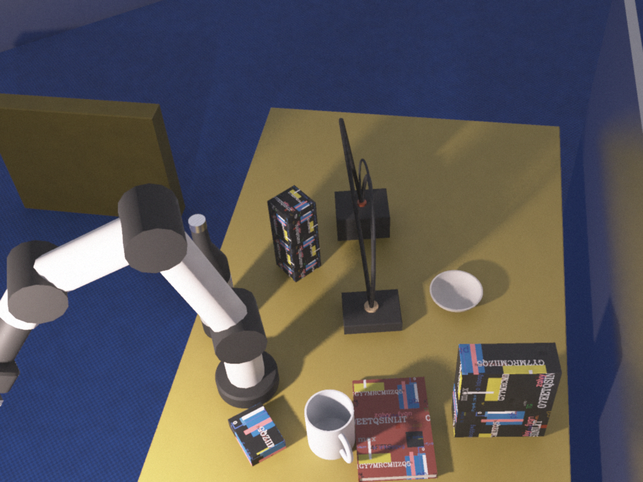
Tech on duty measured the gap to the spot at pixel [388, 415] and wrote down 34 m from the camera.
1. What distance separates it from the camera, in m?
Roughly 1.44 m. The 34 m figure must have the wrong number or unit.
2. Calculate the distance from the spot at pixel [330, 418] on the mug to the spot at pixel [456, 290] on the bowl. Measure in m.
About 0.39 m
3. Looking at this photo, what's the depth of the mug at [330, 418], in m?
About 1.46 m
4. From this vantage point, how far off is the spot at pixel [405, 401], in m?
About 1.46 m
